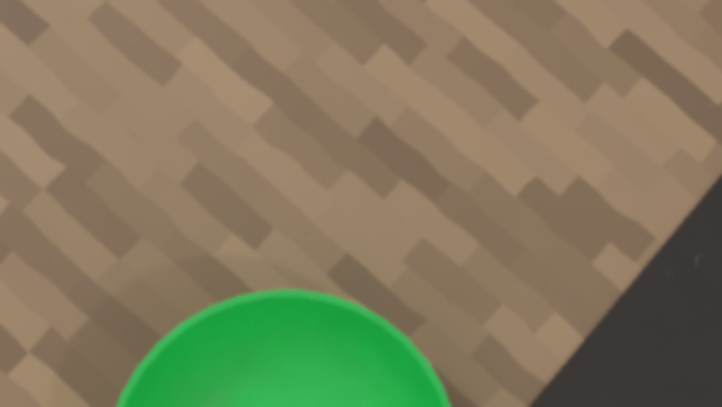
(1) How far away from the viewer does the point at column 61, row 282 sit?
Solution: ~469 millimetres.
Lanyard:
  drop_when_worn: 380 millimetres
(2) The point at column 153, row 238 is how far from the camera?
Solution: ~471 millimetres.
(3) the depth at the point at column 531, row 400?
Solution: ~451 millimetres.
